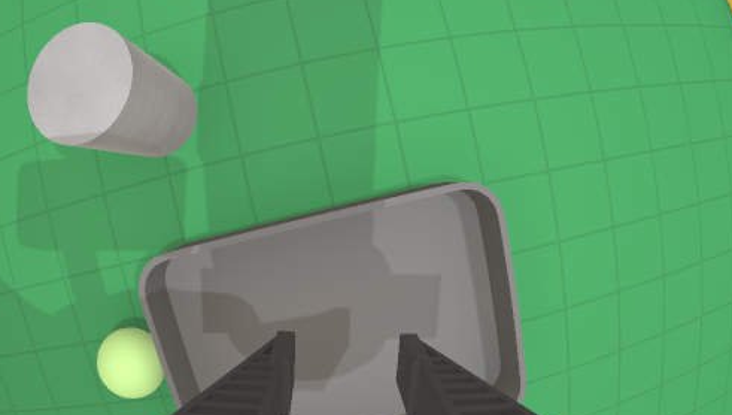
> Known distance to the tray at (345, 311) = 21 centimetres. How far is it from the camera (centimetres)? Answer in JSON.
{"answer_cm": 21}
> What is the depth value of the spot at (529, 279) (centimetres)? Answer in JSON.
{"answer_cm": 22.2}
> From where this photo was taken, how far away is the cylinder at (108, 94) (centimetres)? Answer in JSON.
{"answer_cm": 12.3}
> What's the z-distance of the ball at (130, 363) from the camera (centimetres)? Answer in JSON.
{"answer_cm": 17.2}
